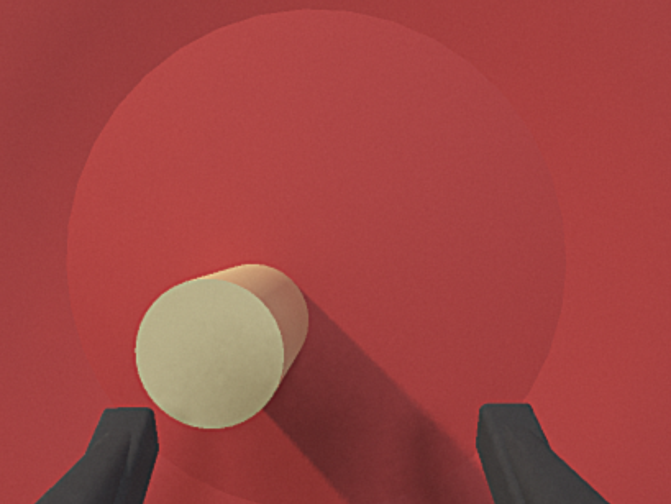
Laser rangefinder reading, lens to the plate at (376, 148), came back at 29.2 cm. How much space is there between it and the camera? 29.2 cm
